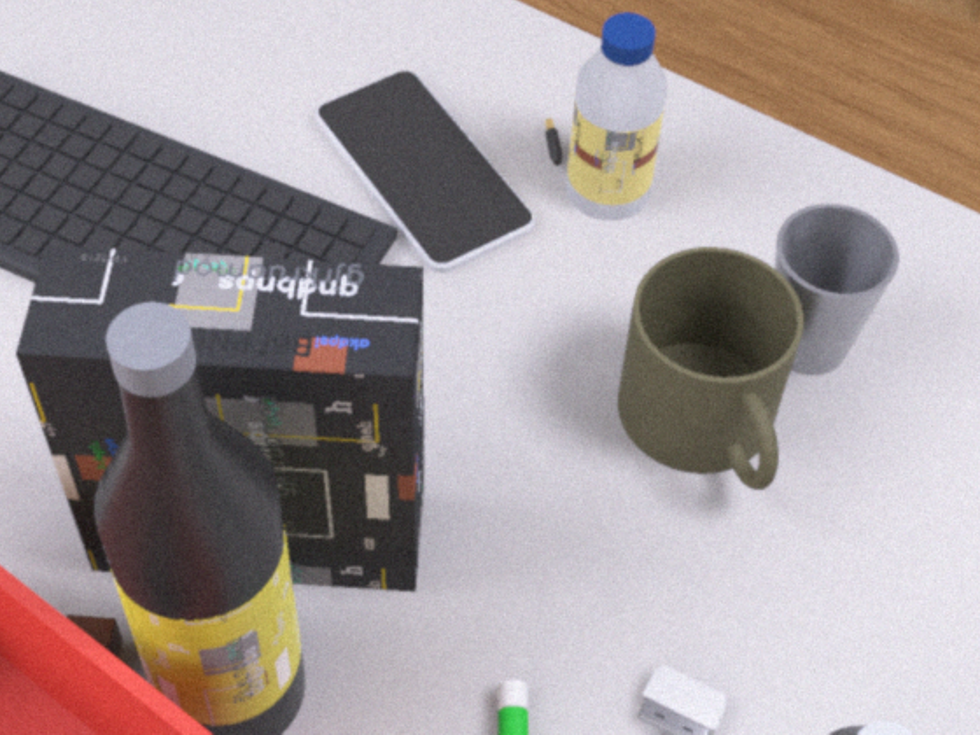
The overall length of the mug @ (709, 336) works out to 12.4 cm.
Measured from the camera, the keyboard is 99.8 cm away.
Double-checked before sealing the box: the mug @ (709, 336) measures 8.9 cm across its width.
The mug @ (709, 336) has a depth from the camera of 98 cm.
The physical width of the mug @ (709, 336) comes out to 8.9 cm.
